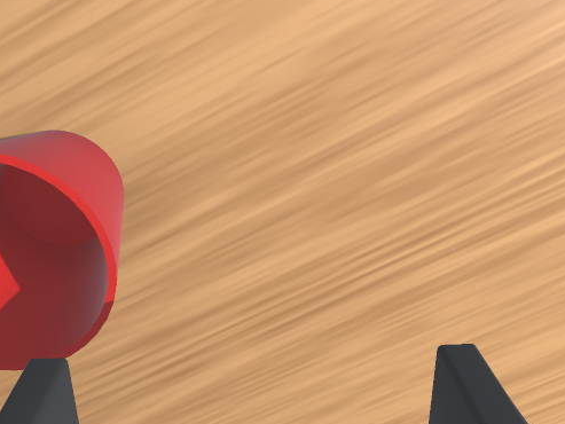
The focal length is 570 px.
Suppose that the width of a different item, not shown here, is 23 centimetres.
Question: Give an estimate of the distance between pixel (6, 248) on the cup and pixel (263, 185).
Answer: About 12 centimetres, straight-line.

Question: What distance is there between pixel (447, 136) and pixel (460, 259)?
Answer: Approximately 6.5 centimetres.

